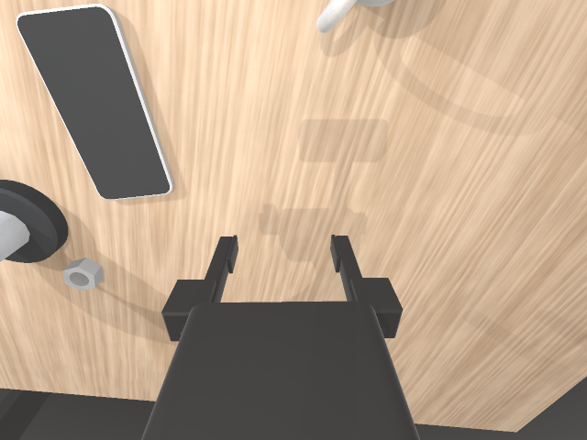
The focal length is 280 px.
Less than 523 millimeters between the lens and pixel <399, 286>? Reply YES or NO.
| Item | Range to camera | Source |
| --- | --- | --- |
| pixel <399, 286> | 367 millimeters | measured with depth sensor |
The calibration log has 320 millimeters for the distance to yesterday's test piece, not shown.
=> YES
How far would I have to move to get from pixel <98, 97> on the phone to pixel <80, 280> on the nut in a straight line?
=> Around 215 millimeters
